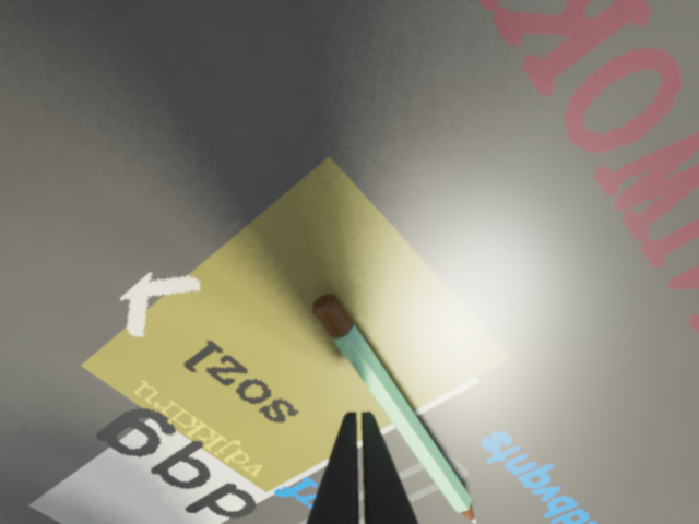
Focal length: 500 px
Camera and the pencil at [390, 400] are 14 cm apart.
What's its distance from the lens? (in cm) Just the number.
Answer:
14
